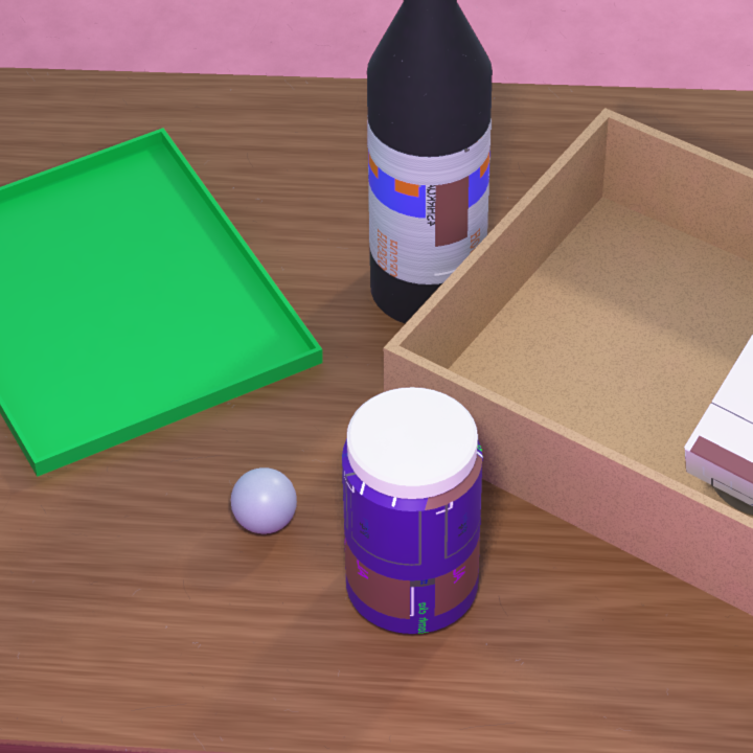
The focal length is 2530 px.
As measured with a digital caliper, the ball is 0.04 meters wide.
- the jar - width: 0.08 meters
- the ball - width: 0.04 meters
